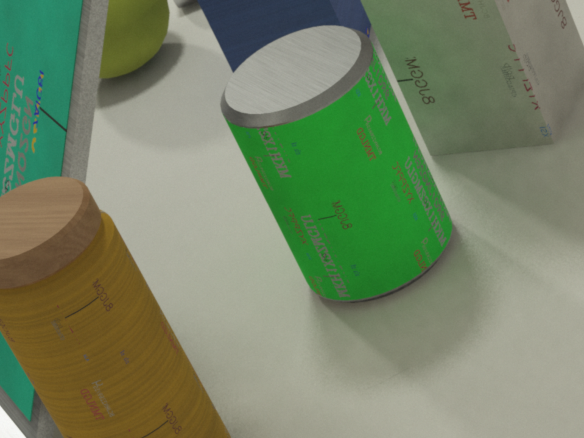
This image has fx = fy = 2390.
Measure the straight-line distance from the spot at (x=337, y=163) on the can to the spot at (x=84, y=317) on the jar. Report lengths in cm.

about 15 cm

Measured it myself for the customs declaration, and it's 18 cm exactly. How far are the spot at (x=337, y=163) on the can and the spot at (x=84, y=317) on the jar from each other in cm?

18 cm

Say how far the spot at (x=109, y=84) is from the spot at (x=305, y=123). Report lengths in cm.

about 43 cm

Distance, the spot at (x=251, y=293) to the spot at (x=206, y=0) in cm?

about 22 cm

